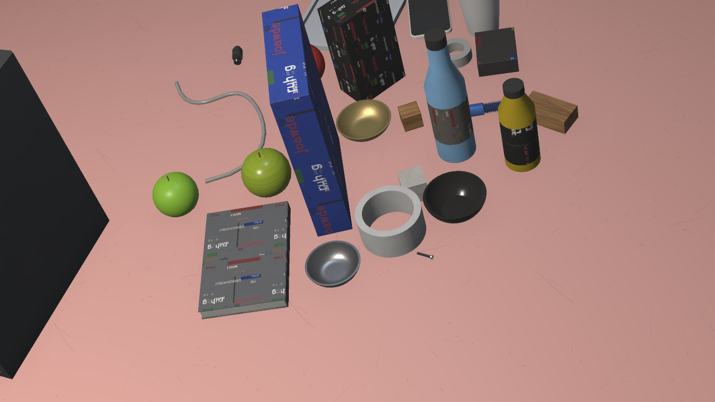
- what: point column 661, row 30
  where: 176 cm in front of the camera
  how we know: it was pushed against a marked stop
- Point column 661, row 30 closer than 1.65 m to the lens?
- No
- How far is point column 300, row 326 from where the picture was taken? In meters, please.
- About 1.51 m
